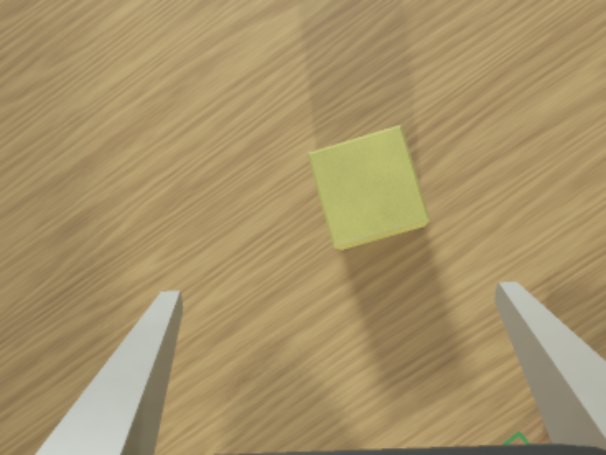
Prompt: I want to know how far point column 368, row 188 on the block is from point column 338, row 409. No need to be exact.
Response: Going straight from point column 368, row 188 on the block to point column 338, row 409 covers 4 in.

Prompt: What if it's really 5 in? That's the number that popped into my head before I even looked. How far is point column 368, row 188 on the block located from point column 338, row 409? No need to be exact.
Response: Straight-line distance, point column 368, row 188 on the block to point column 338, row 409: 4 in.

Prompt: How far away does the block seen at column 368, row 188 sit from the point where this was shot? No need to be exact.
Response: The distance from the camera to the block seen at column 368, row 188 is 9 in.

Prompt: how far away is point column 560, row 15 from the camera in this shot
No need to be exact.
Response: Point column 560, row 15 is at a depth of 11 in.

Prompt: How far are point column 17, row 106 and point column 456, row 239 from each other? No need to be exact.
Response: Going straight from point column 17, row 106 to point column 456, row 239 covers 9 in.

